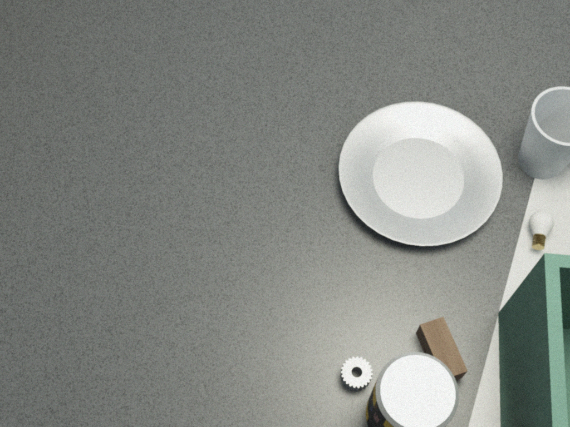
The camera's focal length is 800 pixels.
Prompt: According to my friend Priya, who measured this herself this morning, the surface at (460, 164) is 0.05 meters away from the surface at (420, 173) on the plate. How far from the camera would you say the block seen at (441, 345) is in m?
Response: ~0.837 meters

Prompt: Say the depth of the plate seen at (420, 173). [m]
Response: ~0.955 meters

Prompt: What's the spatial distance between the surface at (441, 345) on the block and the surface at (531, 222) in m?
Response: ~0.188 meters

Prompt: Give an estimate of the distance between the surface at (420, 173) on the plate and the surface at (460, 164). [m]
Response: 0.05 meters

